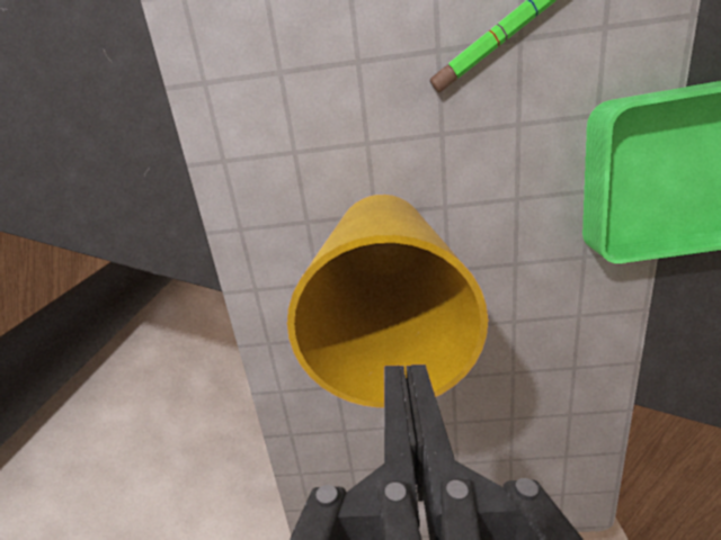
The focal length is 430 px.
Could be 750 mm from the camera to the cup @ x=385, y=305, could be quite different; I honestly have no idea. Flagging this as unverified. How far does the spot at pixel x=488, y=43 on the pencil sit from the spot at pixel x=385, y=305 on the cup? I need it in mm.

approximately 152 mm

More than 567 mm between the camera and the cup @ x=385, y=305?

no

